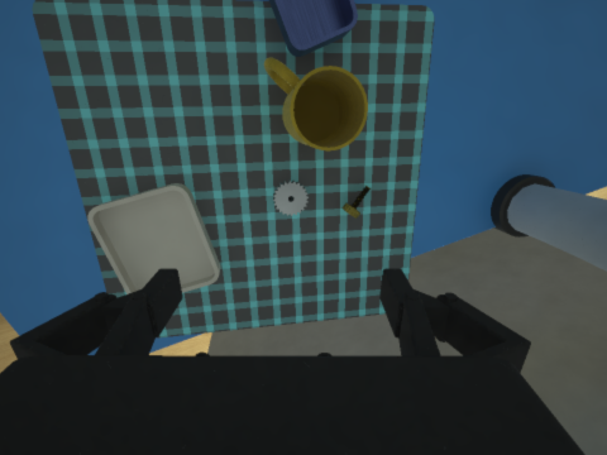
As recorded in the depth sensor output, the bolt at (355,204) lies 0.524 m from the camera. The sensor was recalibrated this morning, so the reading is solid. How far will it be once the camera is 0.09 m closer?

That would be 0.434 m.

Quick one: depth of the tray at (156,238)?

0.51 m.

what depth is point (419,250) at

The camera is 0.594 m from point (419,250).

